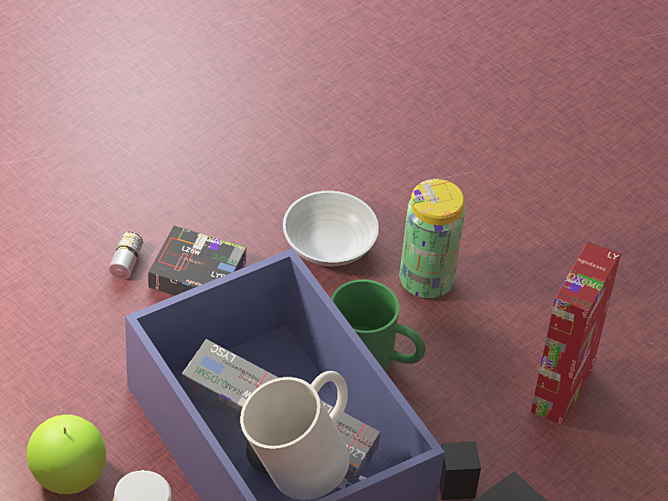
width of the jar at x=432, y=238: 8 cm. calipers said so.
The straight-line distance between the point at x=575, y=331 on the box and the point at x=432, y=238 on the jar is 29 cm.
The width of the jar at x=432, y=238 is 8 cm.
